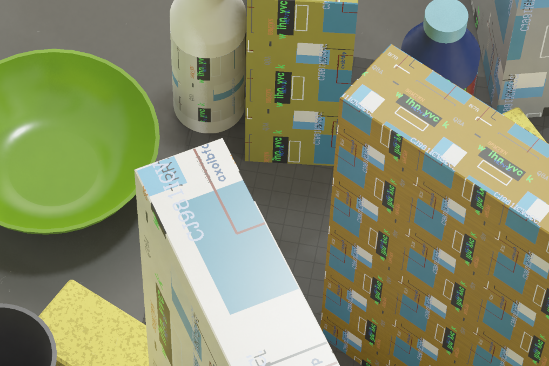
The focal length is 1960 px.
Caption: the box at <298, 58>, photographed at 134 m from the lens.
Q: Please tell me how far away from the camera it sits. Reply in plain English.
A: 134 m can't be right. It looks like about 134 cm.
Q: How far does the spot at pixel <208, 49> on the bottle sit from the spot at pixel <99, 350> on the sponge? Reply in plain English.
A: It comes to 23 cm.
